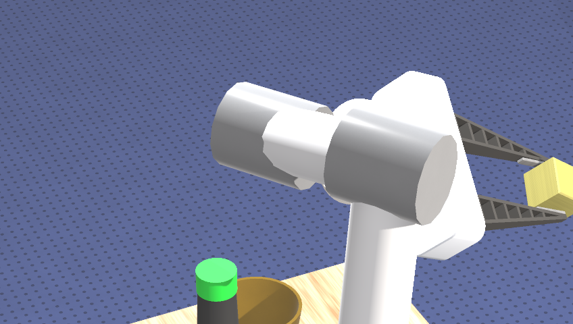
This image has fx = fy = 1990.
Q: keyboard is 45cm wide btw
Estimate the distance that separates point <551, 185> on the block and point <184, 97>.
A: roughly 220cm
